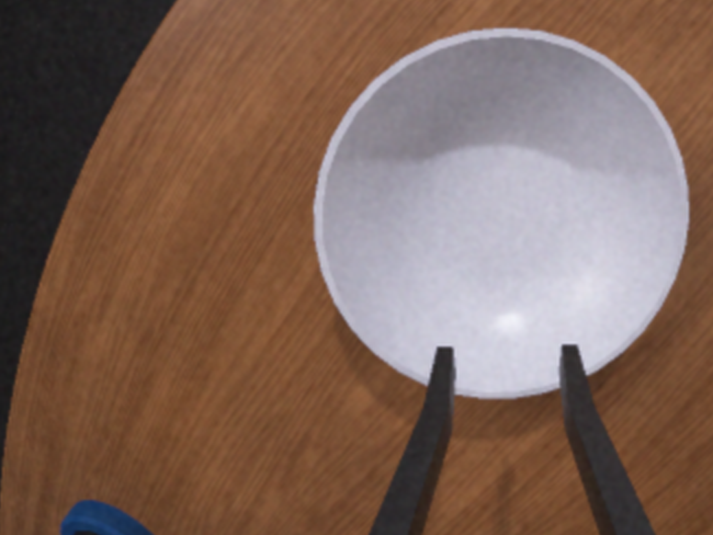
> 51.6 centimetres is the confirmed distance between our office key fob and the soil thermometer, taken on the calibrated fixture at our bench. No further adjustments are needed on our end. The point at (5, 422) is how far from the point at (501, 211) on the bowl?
203.7 centimetres.
